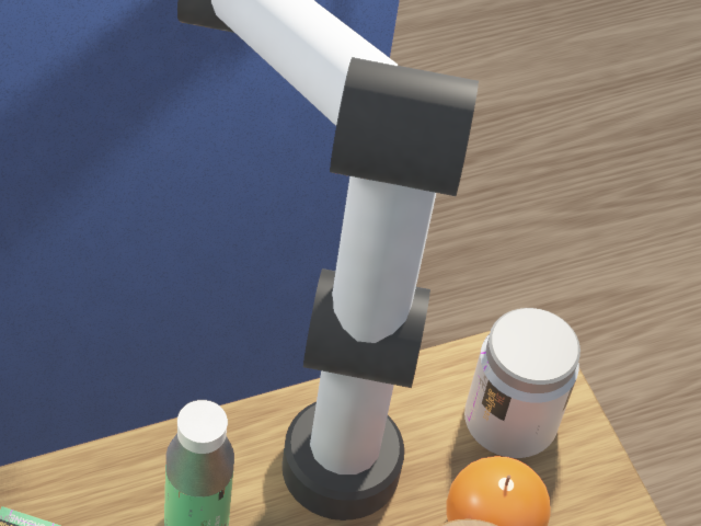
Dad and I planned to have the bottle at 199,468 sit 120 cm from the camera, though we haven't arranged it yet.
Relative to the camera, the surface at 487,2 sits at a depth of 236.1 cm.
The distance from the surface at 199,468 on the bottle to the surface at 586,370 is 101.2 cm.
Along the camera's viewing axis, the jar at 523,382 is 114.1 cm out.
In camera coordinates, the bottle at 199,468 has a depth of 106.1 cm.
